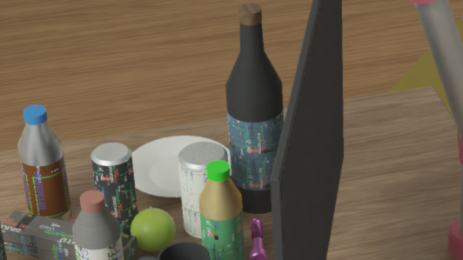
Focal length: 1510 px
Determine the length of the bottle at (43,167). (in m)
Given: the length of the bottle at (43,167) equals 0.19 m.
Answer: 0.19
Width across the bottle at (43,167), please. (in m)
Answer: 0.07
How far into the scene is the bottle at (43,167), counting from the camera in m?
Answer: 2.37
